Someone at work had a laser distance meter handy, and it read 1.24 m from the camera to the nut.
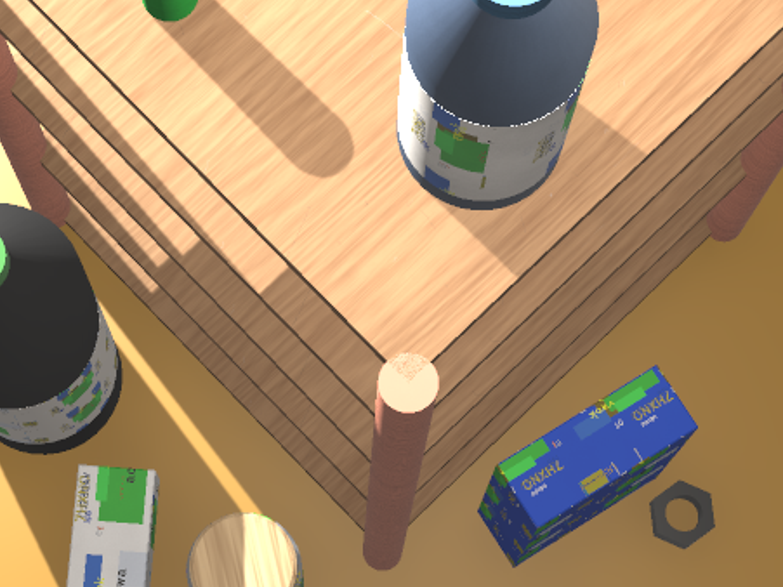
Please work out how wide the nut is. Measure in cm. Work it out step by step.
Distance = 124.0 cm (from the question)
Endpoints: (653, 535), (709, 494)
Apparent span = √((709 - 653)² + (535 - 494)²) = 69 px
Focal length ≈ 2720 px
Actual span = distance · apparent span / focal length = 124.0 · 69 / 2720 = 3.1 cm
